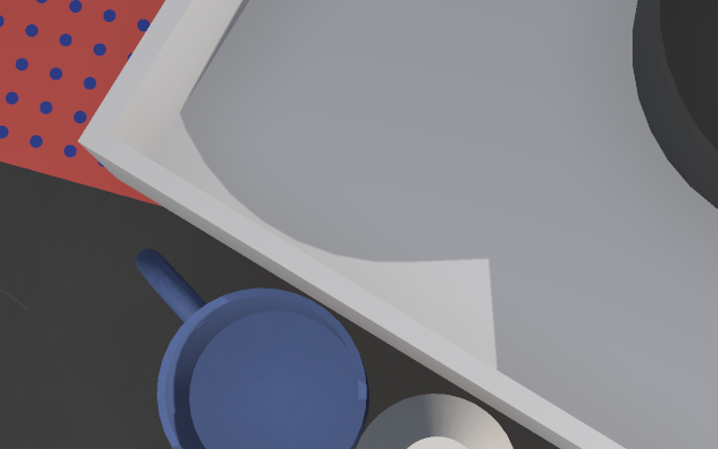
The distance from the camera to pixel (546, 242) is 954 mm.
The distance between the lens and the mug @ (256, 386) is 951 mm.
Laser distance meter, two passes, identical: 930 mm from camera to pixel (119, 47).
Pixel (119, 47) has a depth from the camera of 930 mm.
